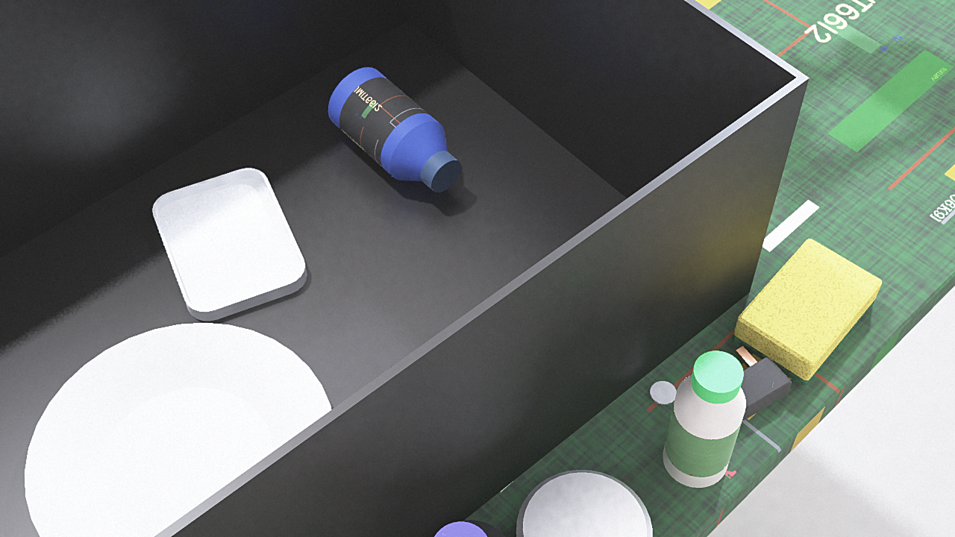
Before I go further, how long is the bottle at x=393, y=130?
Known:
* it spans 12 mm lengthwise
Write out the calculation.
12 mm can't be right, so I'll go by the picture.
Depth ≈ 97.9 cm
Opposite edges: (339, 83), (453, 182)
Span in pixels = √((453 − 339)² + (182 − 83)²) = 151 px
Focal length ≈ 1260 px
Physical span = depth × span in pixels / focal length = 97.9 × 151 / 1260 = 11.7 cm
